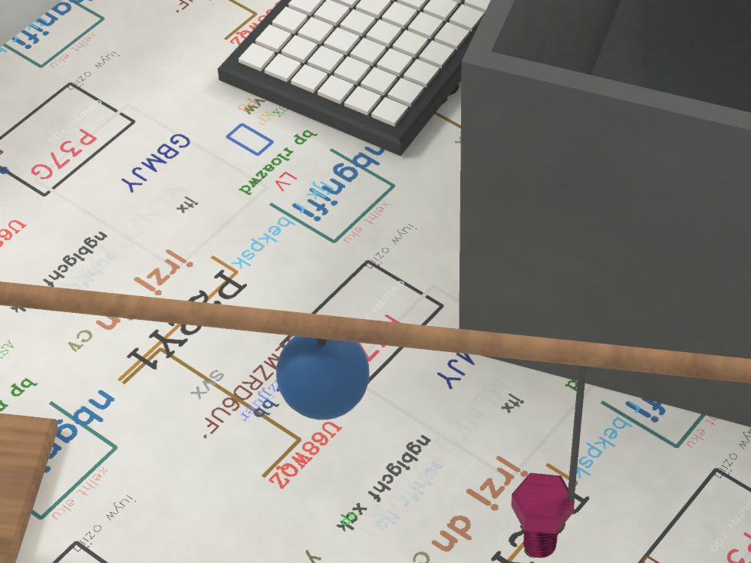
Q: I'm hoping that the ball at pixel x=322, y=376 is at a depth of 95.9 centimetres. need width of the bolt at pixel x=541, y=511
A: 2.6 centimetres.
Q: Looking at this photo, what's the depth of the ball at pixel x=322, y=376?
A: 82 centimetres.
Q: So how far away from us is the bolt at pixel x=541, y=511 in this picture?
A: 88.6 centimetres.
